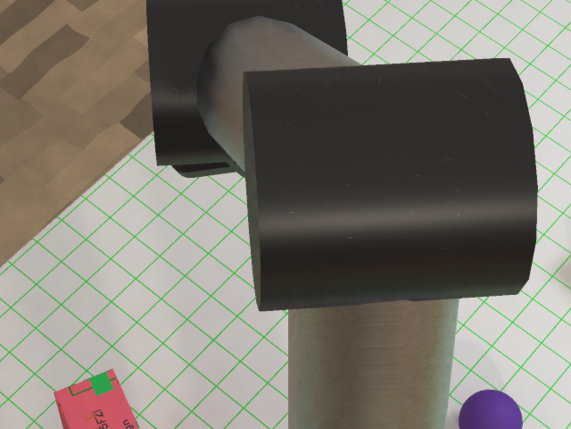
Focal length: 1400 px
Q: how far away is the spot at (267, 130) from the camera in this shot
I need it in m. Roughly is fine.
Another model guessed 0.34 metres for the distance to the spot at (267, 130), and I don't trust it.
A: 0.46 metres.
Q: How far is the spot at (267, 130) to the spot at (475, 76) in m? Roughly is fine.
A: 0.08 metres.
